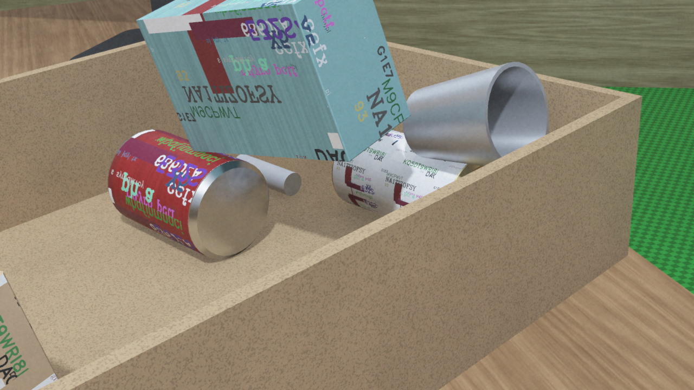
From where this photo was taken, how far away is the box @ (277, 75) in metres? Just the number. 0.582
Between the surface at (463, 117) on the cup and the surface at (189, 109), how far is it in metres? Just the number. 0.193
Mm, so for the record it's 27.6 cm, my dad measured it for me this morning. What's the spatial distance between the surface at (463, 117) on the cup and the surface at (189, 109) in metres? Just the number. 0.276
